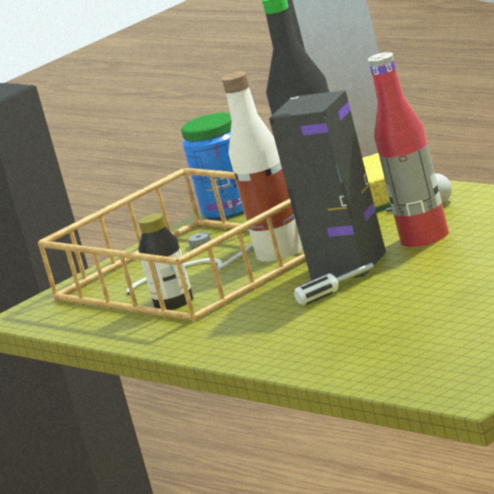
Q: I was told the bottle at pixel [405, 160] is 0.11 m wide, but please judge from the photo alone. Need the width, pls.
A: Approx. 0.06 m
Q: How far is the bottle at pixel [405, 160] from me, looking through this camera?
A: Approx. 3.35 m
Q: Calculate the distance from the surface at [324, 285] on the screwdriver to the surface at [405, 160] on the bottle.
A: Approx. 0.19 m
